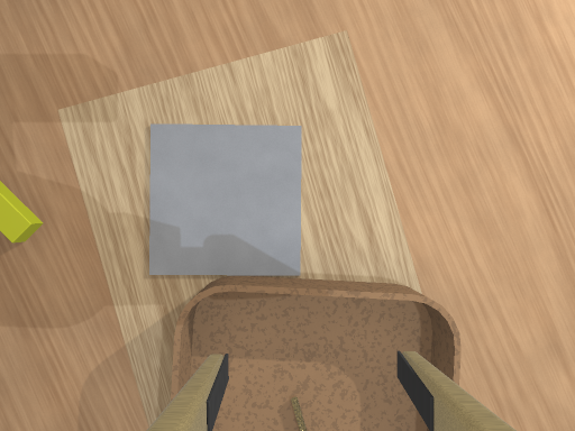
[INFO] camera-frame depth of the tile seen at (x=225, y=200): 26.7 centimetres
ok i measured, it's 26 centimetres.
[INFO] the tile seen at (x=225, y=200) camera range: 26 centimetres
